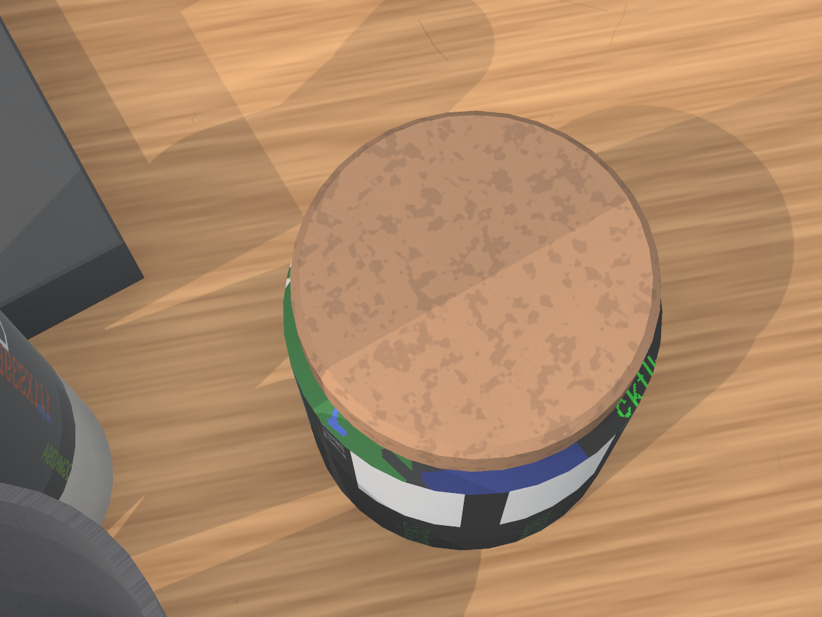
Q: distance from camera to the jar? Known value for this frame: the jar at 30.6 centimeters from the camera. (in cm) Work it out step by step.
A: Distance from the camera = 30.6 cm (your figure)
There's nothing to calculate: the depth is 30.6 cm.
